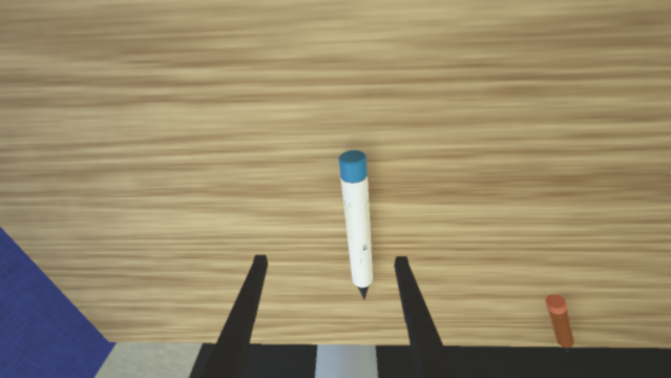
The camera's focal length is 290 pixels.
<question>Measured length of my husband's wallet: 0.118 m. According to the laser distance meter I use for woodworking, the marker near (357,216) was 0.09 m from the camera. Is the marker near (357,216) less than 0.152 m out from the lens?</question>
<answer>Yes.</answer>
